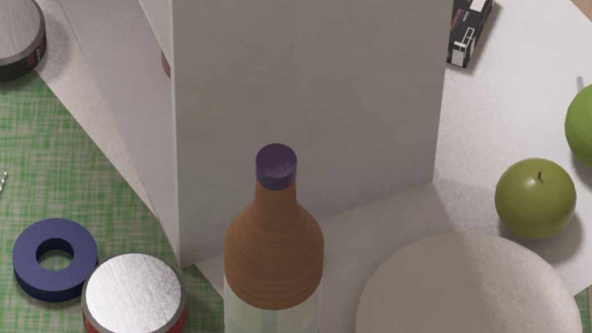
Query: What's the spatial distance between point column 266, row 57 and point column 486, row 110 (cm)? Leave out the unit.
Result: 36
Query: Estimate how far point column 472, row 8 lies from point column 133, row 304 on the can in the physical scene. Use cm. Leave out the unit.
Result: 42
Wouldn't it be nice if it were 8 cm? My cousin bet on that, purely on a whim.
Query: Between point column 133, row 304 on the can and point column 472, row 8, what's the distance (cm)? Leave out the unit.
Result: 42
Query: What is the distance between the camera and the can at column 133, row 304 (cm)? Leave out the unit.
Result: 220
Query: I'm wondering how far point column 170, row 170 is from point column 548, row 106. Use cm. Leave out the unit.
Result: 34
